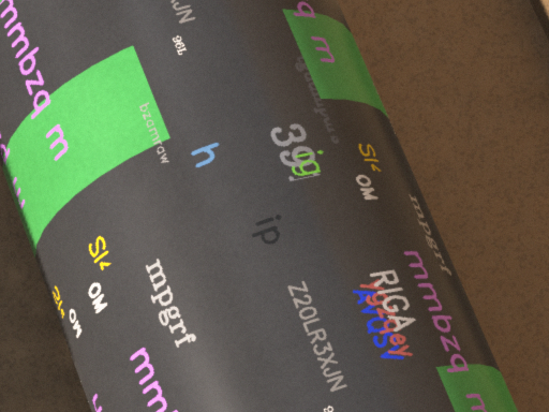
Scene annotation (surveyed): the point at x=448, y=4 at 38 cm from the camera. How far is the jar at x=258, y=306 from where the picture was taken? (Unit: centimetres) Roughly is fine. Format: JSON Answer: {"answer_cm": 29}
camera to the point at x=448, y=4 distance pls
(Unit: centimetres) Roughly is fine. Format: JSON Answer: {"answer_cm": 38}
